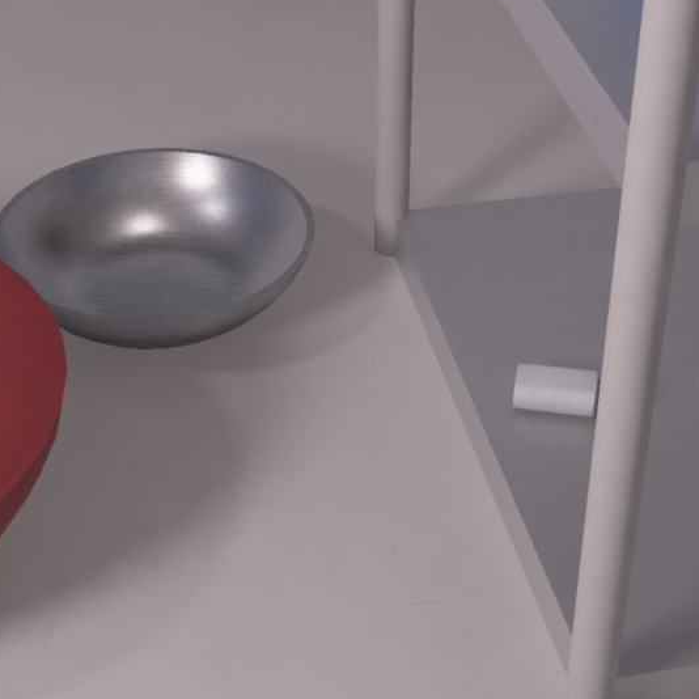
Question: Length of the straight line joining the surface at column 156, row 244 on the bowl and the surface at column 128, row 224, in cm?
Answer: 1.3 cm

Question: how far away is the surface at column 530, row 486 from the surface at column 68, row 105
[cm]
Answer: 32.6 cm

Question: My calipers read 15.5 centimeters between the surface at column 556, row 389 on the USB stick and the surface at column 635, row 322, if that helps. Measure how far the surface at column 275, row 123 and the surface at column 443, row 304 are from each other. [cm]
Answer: 15.9 cm

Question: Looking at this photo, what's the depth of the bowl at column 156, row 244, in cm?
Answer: 60.5 cm

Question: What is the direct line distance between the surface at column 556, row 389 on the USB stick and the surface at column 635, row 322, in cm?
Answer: 15.5 cm

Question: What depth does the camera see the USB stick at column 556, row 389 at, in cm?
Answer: 50.7 cm

